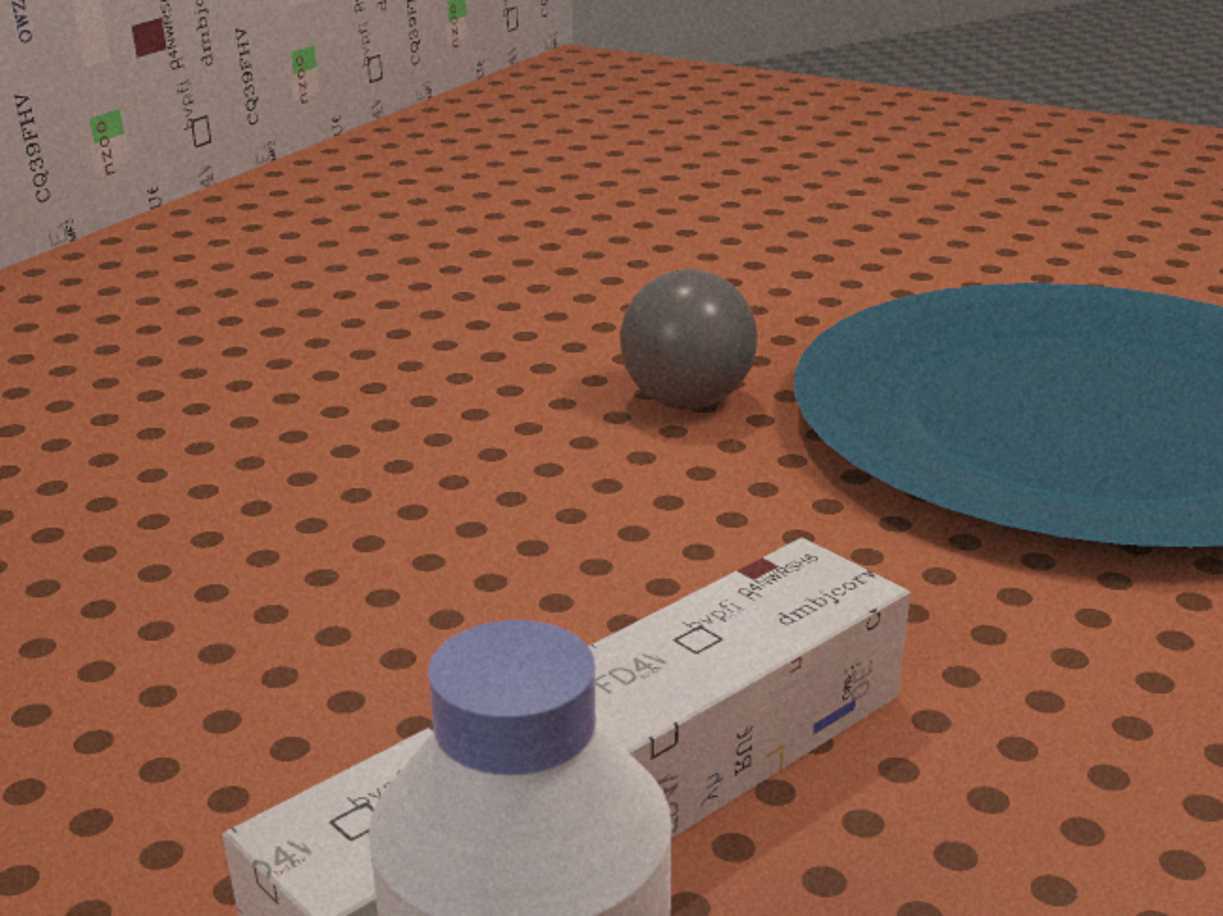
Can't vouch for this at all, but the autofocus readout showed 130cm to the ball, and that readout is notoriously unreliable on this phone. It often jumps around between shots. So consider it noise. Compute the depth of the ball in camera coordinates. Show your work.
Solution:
True span ~ 5.4 cm
Edges: (620, 339), (756, 339)
Span in pixels = 756 - 620 = 136 px
Focal length ~ 1510 px
Depth = focal length * true span / span in pixels = 1510 * 5.4 / 136 = 60.0 cm
